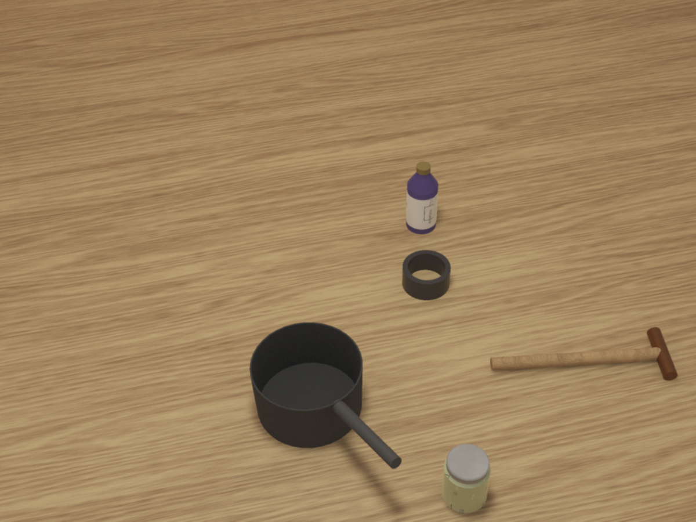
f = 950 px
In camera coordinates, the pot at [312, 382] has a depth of 1.78m.
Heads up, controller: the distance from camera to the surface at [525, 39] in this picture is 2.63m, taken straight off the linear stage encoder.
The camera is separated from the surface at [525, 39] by 2.63m.
